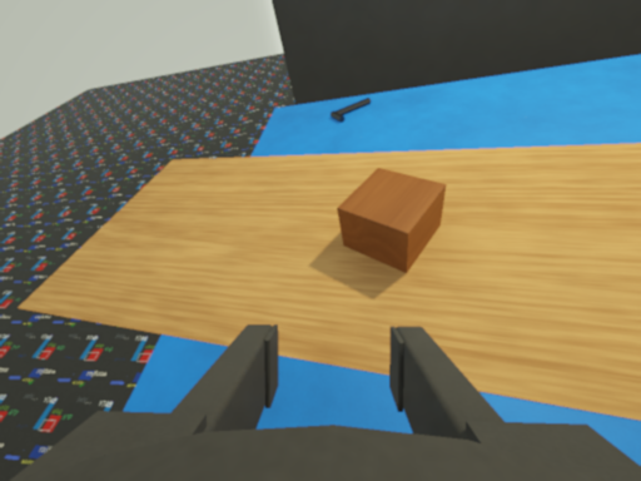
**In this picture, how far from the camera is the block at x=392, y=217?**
About 202 mm.

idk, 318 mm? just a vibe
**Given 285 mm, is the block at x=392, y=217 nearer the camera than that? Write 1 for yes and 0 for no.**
1

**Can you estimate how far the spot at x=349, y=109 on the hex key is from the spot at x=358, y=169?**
roughly 154 mm

